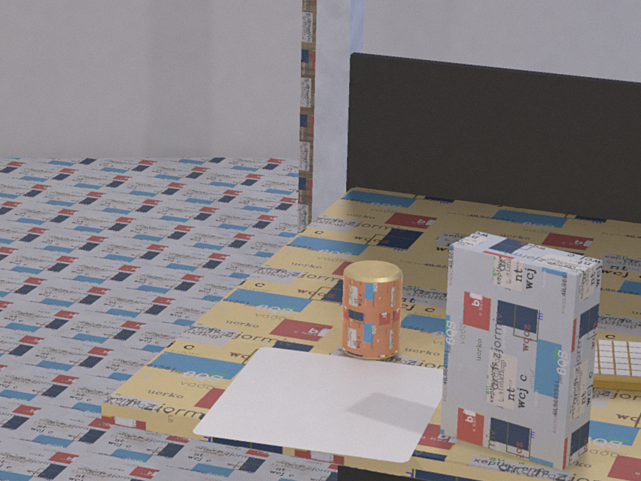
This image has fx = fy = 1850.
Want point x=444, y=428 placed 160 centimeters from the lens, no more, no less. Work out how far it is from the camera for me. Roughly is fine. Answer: 211 centimeters from the camera.
